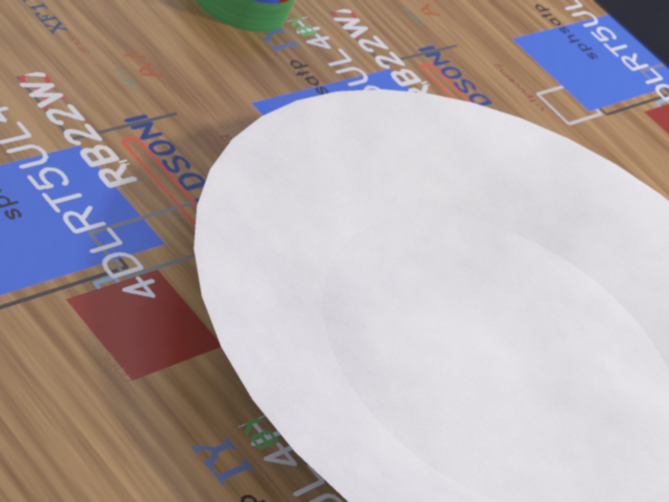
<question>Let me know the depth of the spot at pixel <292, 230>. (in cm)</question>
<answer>57.9 centimeters</answer>
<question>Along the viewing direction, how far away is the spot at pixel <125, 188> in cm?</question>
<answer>57.7 centimeters</answer>
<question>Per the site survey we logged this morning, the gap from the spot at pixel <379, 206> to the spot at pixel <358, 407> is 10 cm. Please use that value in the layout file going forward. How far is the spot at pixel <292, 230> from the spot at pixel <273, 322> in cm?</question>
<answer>4.9 centimeters</answer>
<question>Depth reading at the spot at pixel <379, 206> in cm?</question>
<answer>58.5 centimeters</answer>
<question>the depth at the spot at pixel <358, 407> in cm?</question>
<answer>50.8 centimeters</answer>
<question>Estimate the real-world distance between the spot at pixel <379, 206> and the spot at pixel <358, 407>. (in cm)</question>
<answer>10 centimeters</answer>
